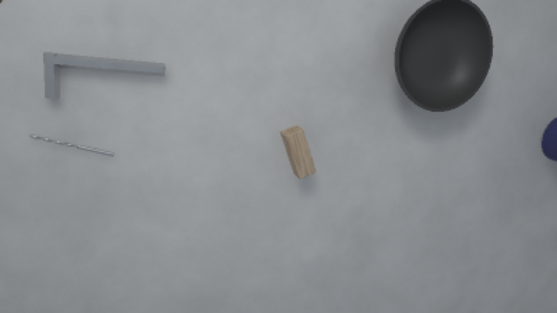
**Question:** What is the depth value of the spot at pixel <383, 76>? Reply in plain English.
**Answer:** 379 mm or so.

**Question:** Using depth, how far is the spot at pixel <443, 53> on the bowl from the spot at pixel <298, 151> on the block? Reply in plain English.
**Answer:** My estimate is 173 mm.

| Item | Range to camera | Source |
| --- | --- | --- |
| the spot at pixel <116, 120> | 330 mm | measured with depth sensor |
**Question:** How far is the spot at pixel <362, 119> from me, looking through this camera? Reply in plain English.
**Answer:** 386 mm.

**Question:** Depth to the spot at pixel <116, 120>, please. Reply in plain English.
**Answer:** According to the information above, 330 mm.

